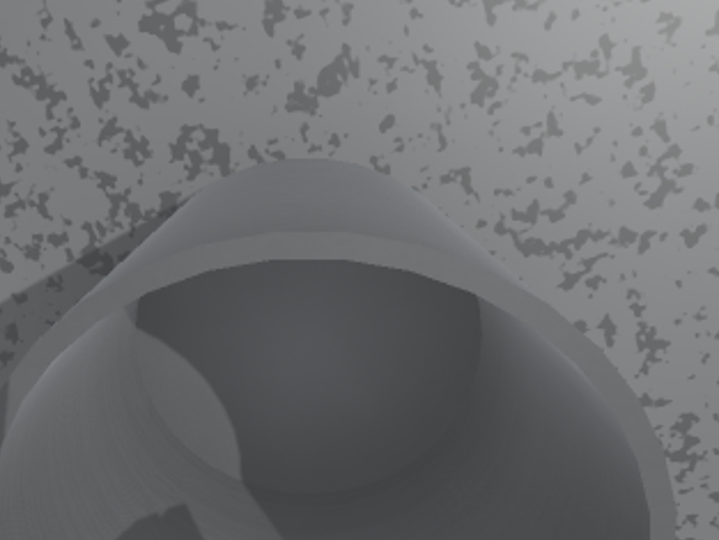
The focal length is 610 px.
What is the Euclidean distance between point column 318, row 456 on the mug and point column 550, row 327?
10.2 centimetres

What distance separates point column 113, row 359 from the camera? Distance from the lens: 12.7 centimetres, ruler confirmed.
12.7 centimetres

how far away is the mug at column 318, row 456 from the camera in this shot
15.9 centimetres

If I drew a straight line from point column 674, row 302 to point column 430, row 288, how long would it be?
5.8 centimetres

